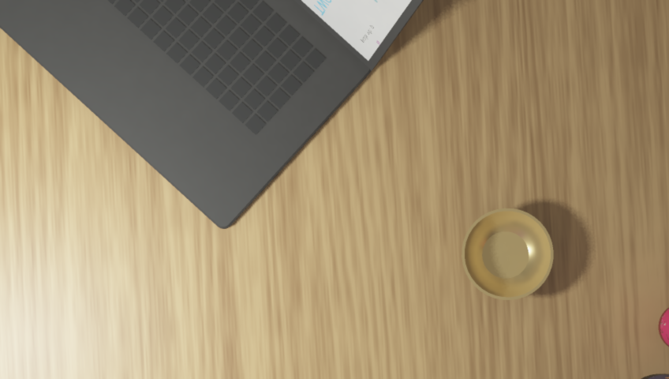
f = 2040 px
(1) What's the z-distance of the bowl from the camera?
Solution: I'd estimate 7.1 feet.
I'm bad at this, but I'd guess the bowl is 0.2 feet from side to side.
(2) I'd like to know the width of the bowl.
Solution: Somewhere near 0.3 feet.
